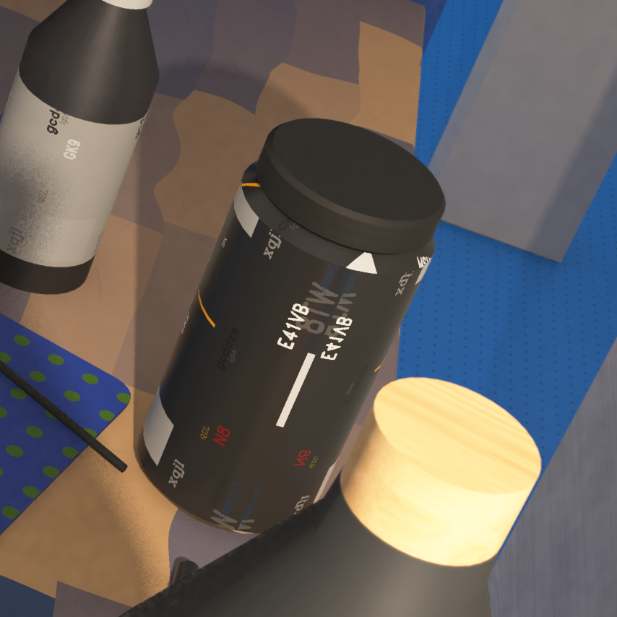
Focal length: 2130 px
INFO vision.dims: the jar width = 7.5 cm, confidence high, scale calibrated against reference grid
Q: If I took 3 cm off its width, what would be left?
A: 4.5 cm
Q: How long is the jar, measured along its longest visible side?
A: 16.4 cm
